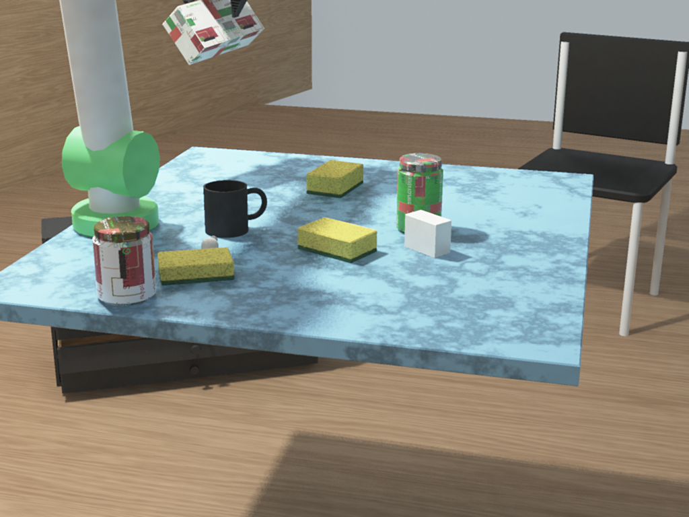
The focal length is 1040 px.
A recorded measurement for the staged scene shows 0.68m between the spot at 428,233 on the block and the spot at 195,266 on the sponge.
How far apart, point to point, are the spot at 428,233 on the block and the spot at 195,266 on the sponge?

0.68m

